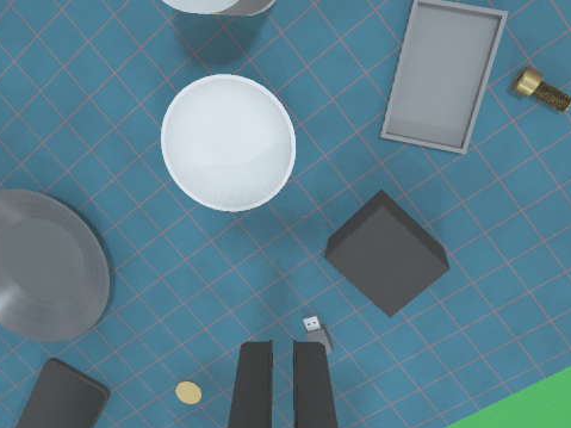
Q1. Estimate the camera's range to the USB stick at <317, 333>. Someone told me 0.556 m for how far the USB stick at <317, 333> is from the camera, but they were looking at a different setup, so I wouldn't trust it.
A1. 0.466 m

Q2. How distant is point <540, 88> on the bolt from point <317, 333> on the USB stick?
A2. 0.252 m

